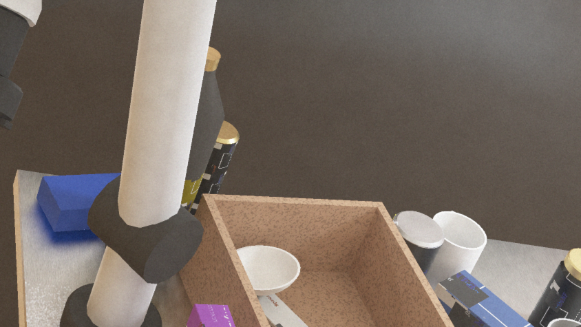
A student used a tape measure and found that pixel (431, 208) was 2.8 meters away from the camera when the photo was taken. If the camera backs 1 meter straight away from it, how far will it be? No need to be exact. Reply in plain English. That would be 3.8 meters.
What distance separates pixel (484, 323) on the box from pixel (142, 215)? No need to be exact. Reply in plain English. 0.6 meters
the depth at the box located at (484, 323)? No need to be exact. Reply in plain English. The camera is 2.1 meters from the box located at (484, 323).
